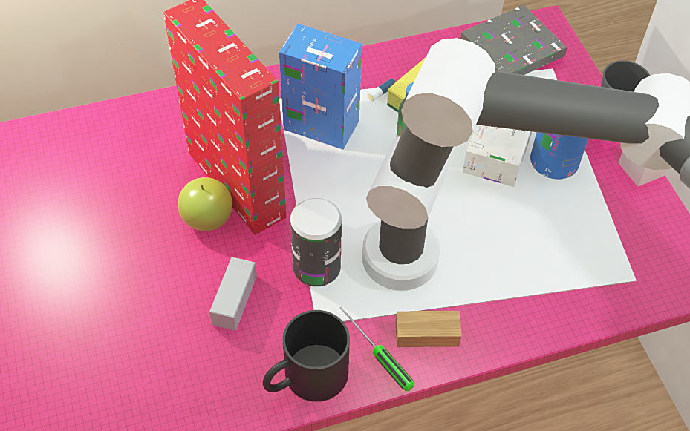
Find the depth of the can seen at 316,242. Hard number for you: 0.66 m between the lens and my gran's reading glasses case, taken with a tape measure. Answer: Around 1.25 m
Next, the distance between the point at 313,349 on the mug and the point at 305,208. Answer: Around 0.19 m
